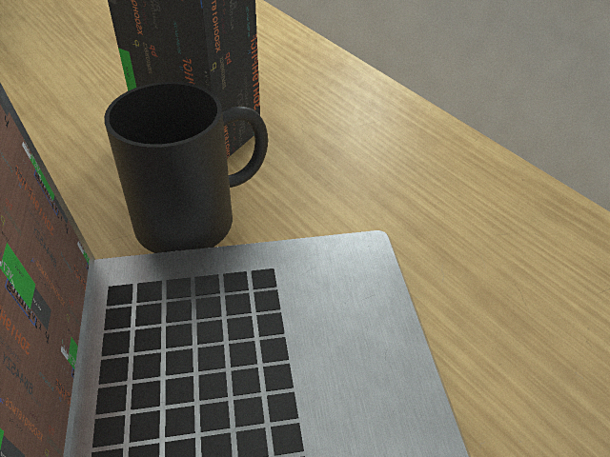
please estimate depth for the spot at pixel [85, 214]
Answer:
45.1 centimeters.
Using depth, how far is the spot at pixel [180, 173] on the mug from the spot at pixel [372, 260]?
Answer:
14.4 centimeters.
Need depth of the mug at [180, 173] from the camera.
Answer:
36.8 centimeters.
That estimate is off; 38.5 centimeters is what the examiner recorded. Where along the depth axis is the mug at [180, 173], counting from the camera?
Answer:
38.5 centimeters.
